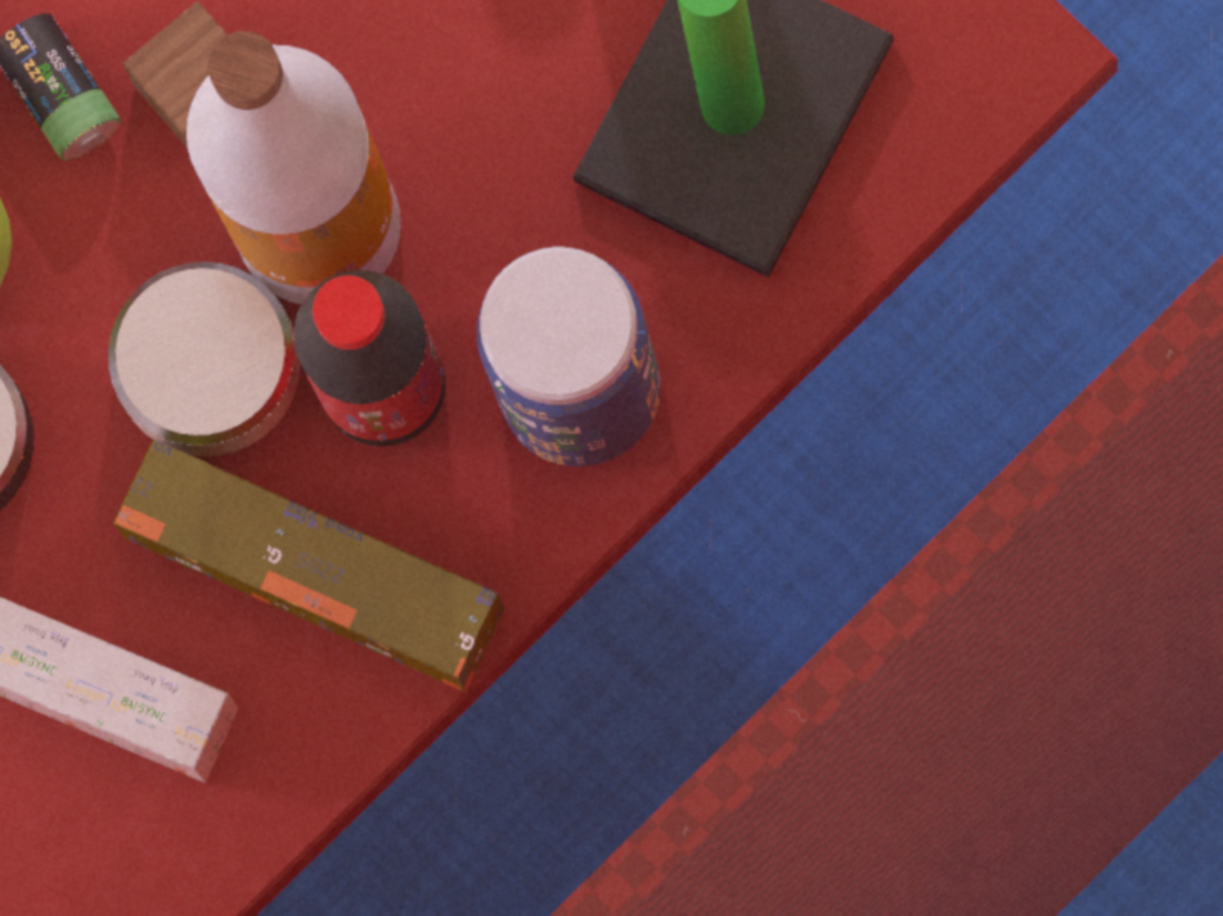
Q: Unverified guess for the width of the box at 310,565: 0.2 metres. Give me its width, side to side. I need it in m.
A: 0.05 metres.
